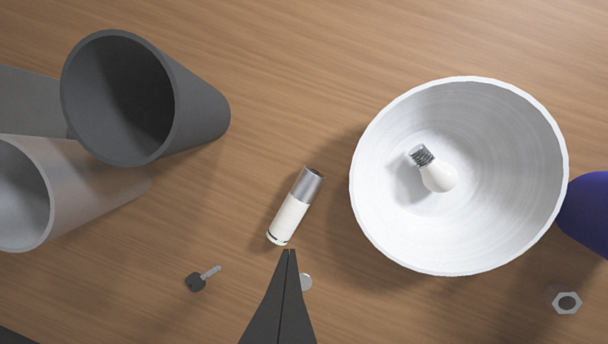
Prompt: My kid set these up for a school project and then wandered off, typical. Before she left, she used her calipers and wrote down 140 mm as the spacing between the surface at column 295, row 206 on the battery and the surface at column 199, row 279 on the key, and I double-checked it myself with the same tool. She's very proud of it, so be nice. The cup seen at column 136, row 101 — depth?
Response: 177 mm

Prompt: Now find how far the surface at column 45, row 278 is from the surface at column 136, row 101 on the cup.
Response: 271 mm

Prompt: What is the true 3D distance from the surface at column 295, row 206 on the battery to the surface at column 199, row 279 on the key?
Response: 140 mm

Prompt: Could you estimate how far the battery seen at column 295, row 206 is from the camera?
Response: 200 mm

